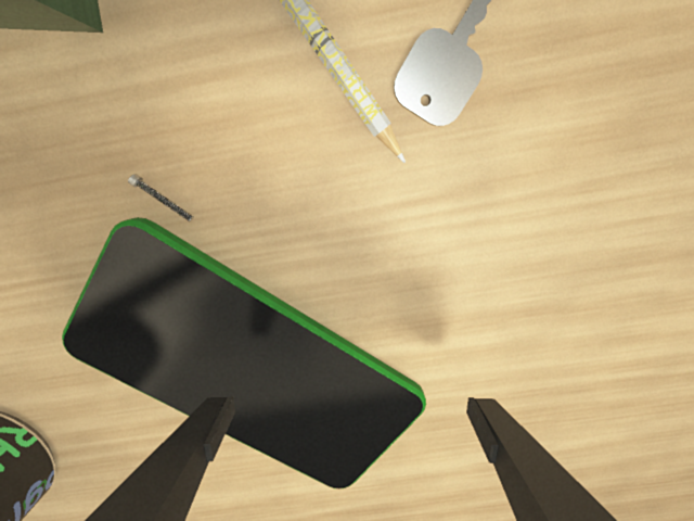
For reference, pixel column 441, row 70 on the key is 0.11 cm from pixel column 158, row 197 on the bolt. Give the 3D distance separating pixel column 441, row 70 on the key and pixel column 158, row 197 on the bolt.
0.11 cm can't be right. It looks like about 0.114 m.
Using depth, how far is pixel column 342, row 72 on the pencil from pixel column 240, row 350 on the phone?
about 0.117 m
